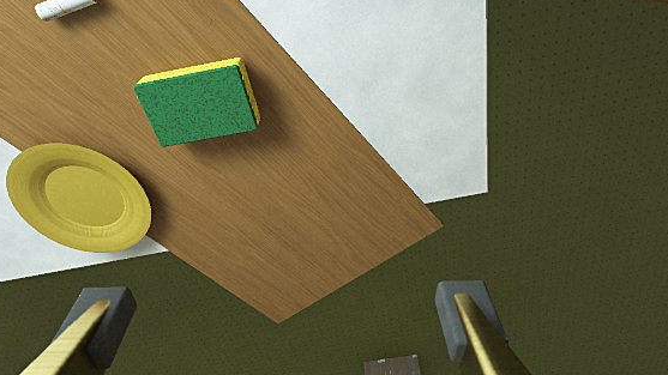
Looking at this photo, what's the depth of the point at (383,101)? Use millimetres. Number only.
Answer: 421
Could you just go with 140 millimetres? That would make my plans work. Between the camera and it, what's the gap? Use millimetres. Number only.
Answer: 421
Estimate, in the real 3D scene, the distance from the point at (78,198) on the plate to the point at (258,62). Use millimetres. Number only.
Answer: 271
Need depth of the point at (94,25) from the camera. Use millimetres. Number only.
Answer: 370
